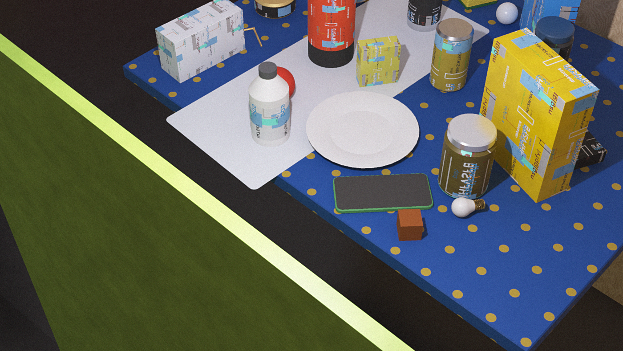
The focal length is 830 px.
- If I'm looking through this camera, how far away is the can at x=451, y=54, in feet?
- Approx. 4.7 feet.
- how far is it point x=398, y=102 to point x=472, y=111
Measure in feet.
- Approx. 0.4 feet.
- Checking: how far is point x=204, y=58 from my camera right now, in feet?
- Approx. 5 feet.
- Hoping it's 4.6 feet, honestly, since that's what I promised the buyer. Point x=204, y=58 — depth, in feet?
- Approx. 5 feet.
